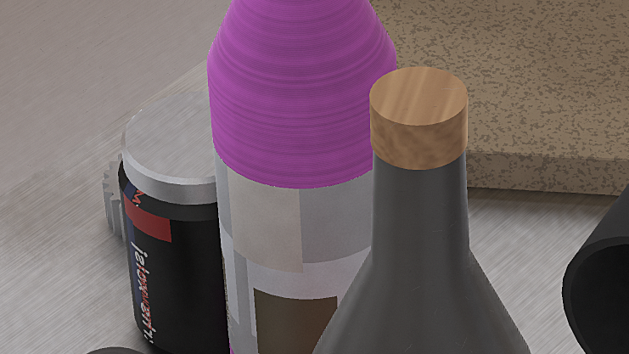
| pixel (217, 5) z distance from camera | 92 inches |
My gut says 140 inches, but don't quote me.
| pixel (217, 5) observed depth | 92 inches |
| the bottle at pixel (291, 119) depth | 34 inches |
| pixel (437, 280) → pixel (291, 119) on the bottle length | 7 inches |
